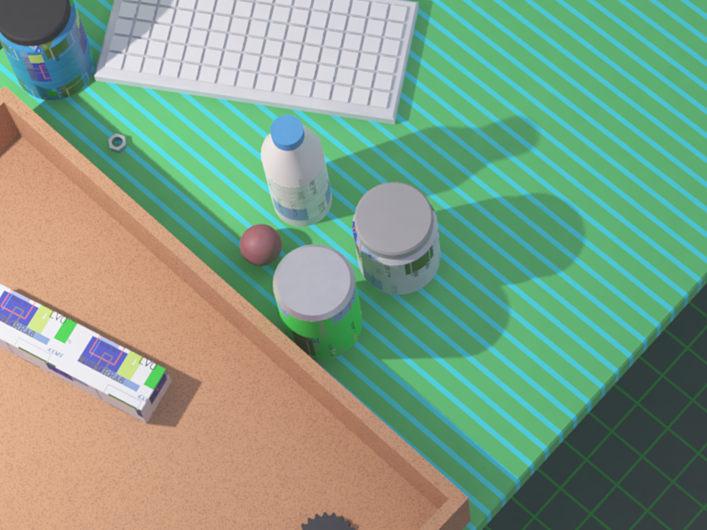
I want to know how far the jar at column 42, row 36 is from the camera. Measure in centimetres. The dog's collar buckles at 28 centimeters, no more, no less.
223 centimeters
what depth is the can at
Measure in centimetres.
212 centimeters
